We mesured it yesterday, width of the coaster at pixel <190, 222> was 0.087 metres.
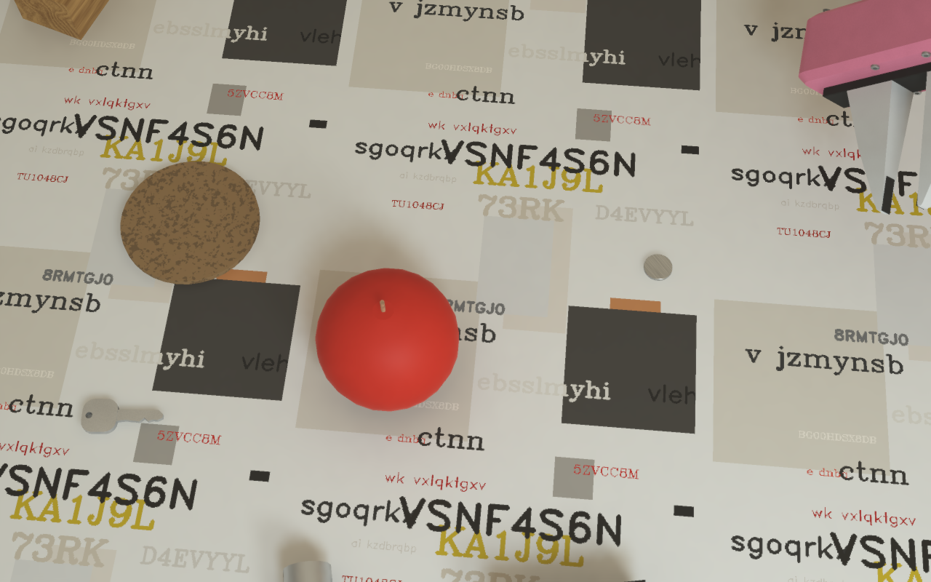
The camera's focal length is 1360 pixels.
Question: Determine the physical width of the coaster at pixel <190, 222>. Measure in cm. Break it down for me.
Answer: Actual size ≈ 8.7 cm (given)
So the width is 8.7 cm.
